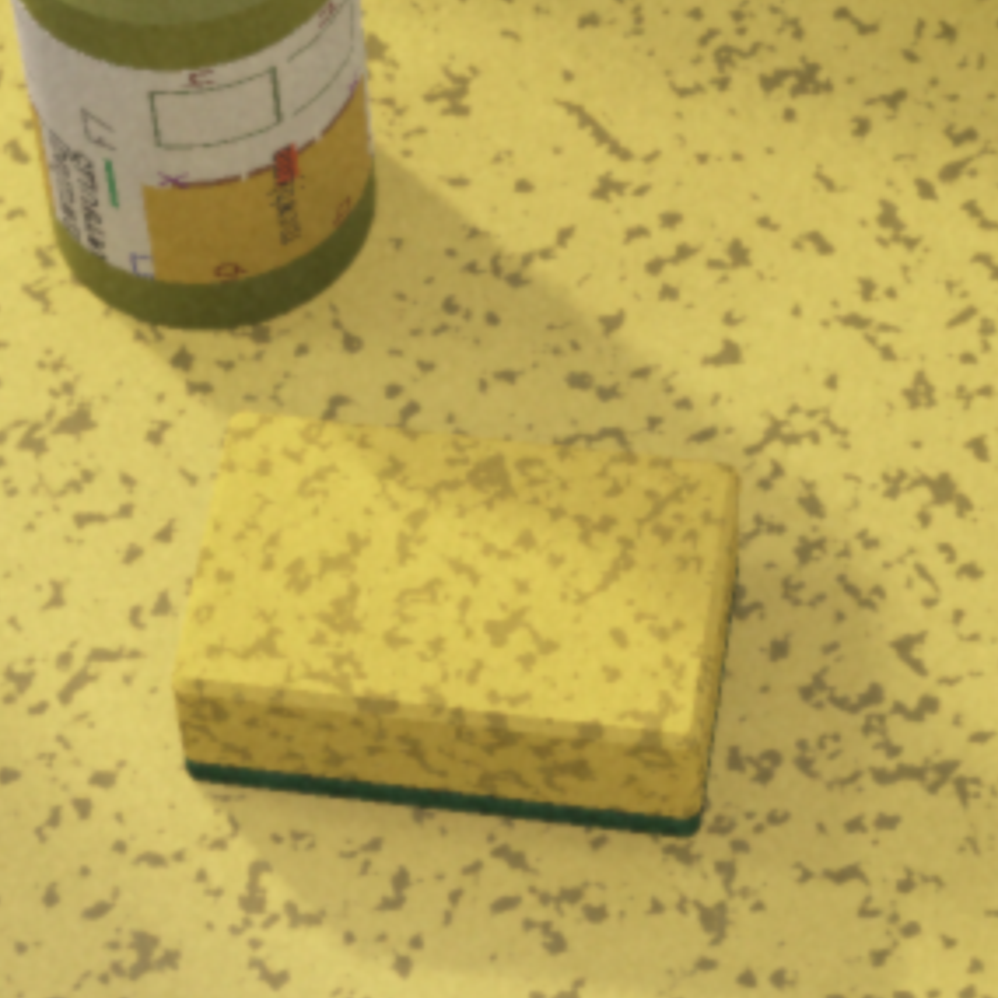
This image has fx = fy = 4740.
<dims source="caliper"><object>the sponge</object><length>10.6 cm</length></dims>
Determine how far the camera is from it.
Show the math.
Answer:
Physical size: about 10.6 cm (your figure)
Opposite edges: (193, 591), (725, 653)
Size in pixels = sqrt((725 - 193)^2 + (653 - 591)^2) = 536 px
Distance from the camera = focal length * physical size / size in pixels = 4740 * 10.6 / 536 = 93.7 cm
